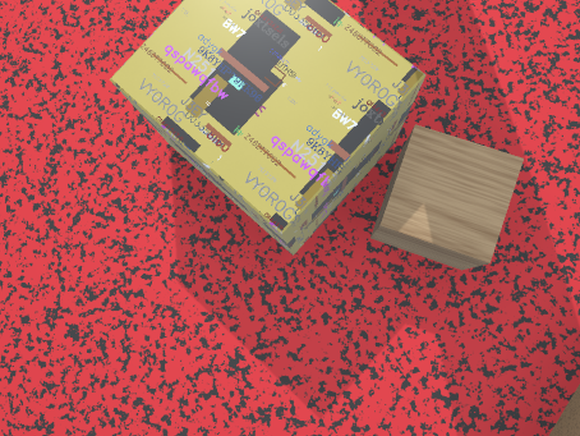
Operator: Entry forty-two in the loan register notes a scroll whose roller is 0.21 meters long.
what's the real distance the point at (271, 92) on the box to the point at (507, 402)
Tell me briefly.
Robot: It's about 0.189 meters.
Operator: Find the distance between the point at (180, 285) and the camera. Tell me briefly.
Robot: Roughly 0.298 meters.
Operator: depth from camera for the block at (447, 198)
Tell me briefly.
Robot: I'd estimate 0.249 meters.
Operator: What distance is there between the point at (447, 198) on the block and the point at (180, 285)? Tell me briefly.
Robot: That's roughly 0.142 meters.
